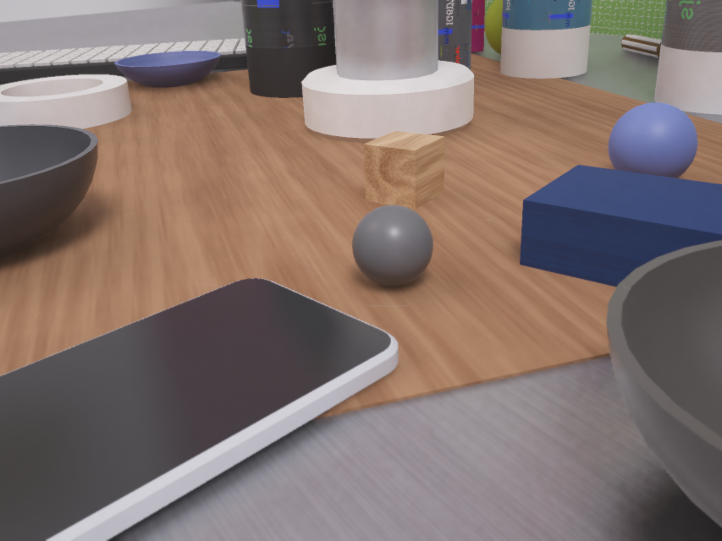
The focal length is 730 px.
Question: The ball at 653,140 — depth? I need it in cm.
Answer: ~33.6 cm

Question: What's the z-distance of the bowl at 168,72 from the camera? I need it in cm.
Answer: ~65.4 cm

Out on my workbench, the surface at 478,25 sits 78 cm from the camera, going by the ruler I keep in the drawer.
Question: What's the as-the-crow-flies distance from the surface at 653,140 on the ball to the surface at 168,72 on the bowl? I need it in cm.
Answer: ~45.4 cm

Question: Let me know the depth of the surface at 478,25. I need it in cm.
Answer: 78 cm

